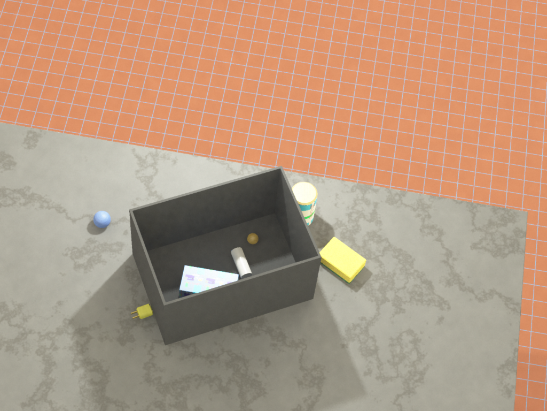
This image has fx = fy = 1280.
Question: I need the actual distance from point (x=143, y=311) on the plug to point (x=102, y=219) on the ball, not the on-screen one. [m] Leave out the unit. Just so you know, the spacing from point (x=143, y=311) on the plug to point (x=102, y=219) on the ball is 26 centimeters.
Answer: 0.26

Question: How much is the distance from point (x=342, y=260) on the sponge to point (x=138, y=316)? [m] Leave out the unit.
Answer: 0.51

